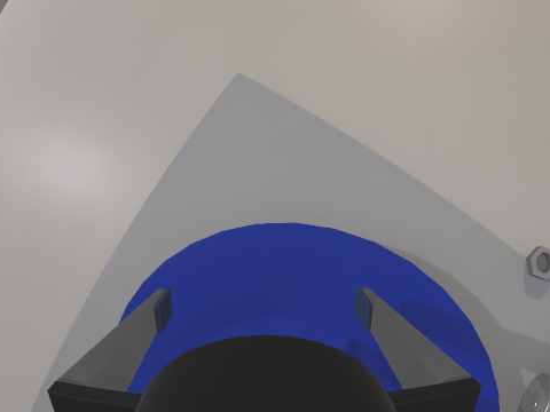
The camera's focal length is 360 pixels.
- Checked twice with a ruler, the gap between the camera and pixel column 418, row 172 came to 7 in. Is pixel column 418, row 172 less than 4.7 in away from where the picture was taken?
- Nope.
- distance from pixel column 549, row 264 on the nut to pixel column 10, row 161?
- Straight line: 17.6 in.
